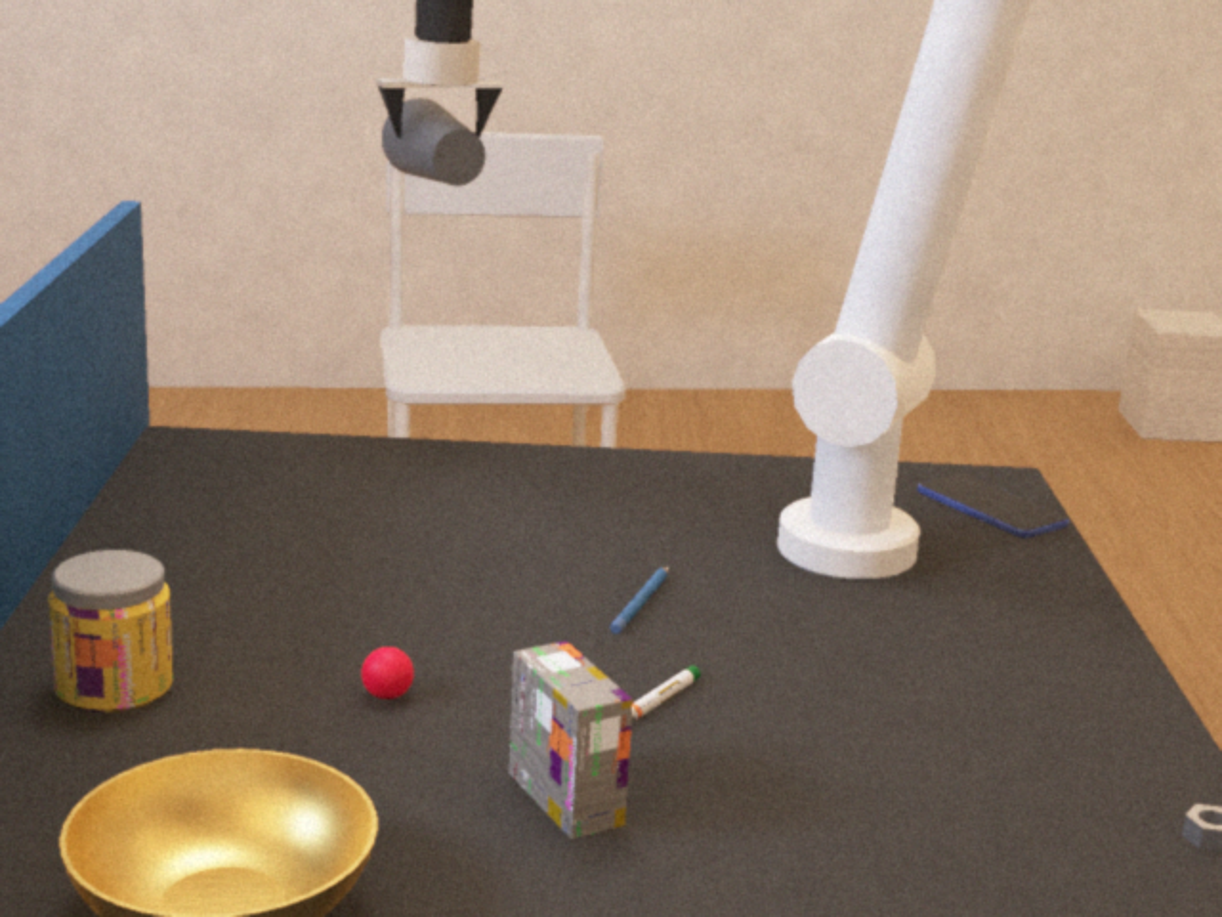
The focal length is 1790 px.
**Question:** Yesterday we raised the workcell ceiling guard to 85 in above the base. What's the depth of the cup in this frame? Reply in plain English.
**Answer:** The camera is separated from the cup by 68.3 in.

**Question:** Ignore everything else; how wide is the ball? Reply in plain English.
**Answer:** For the ball, the width is 1.5 in.

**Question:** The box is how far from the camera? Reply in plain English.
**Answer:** The distance from the camera to the box is 47.2 in.

